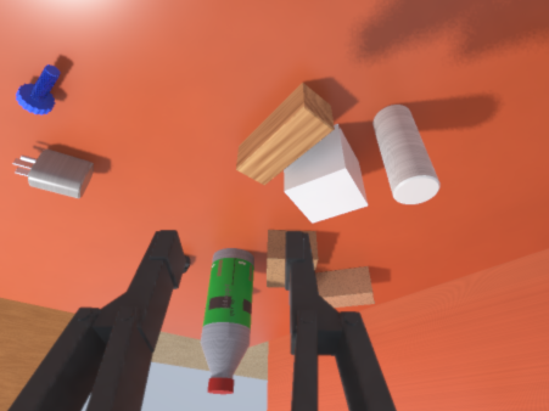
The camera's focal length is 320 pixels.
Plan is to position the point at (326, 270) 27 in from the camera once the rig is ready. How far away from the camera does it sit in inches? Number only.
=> 19.7
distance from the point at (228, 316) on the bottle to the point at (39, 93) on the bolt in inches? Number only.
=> 11.6
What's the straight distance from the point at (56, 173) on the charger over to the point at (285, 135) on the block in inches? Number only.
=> 8.3
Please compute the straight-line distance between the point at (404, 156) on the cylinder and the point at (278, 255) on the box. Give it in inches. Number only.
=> 8.2
